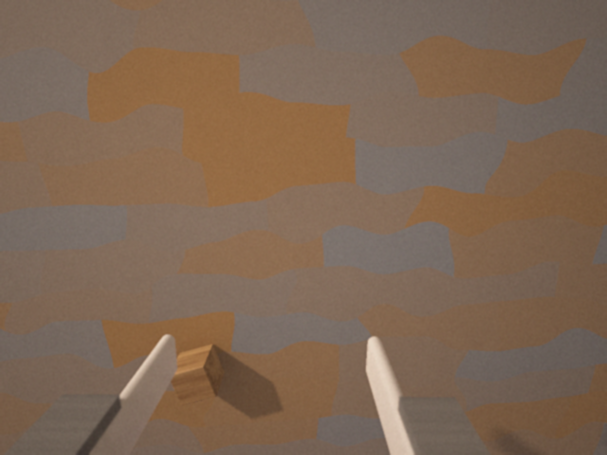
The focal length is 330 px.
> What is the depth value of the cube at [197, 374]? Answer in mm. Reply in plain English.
It's roughly 213 millimeters from the lens.
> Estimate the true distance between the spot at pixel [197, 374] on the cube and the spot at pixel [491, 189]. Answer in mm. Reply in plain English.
Roughly 226 millimeters in a straight line.
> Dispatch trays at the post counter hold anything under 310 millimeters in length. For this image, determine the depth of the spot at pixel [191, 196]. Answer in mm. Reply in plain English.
It's about 210 millimeters away.
